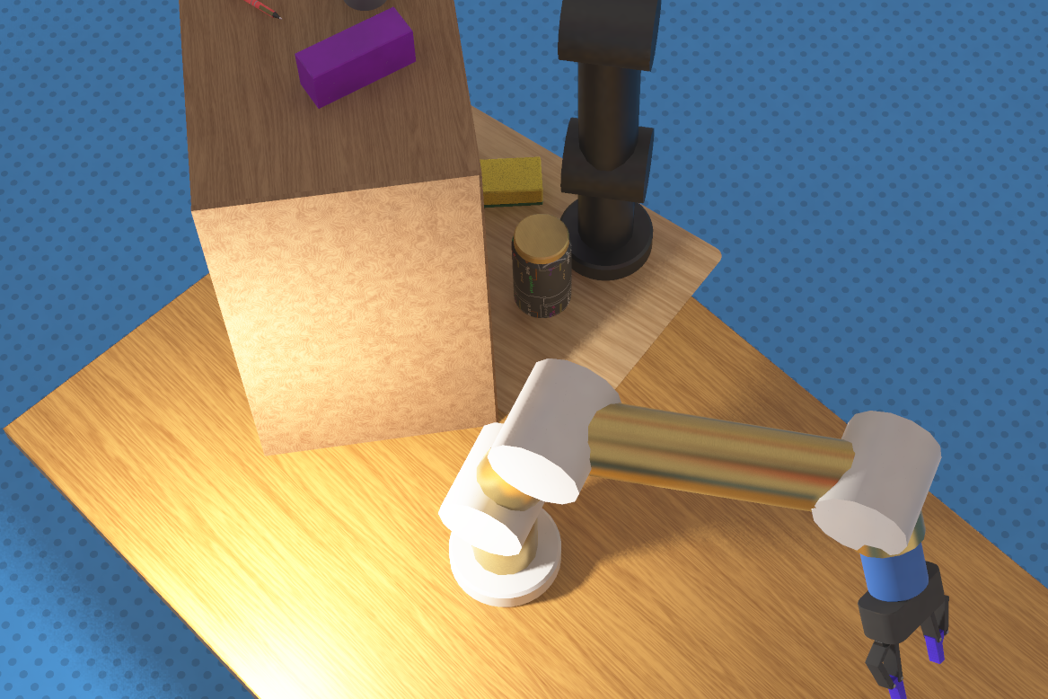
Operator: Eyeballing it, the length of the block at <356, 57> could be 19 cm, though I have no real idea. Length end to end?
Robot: Roughly 13 cm at its longest.
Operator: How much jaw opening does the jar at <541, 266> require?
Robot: It's about 8 cm across.
